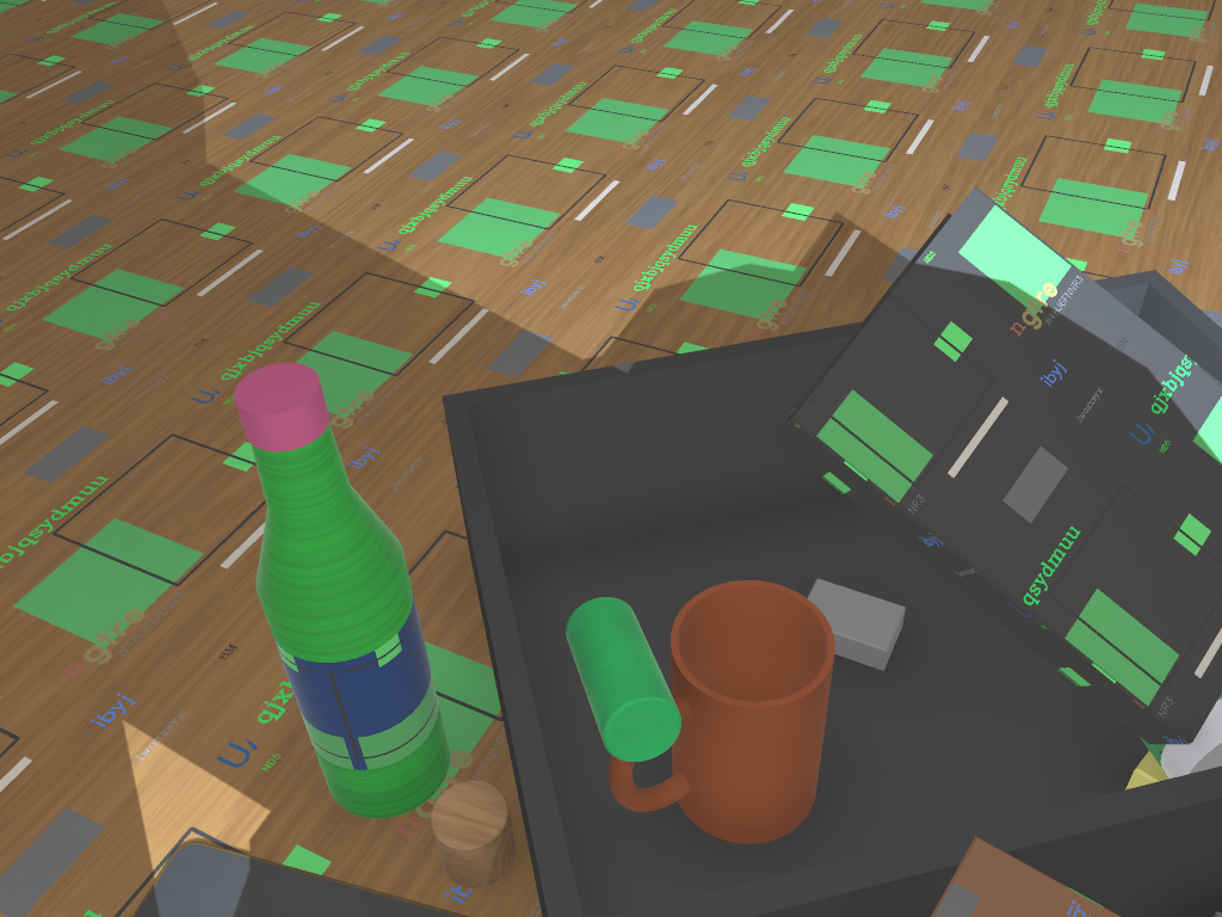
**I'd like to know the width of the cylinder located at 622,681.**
Looks like 1.2 inches.

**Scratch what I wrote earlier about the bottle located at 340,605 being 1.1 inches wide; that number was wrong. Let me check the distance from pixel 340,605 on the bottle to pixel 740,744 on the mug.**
Estimated: 6.7 inches.

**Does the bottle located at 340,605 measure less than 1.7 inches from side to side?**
No

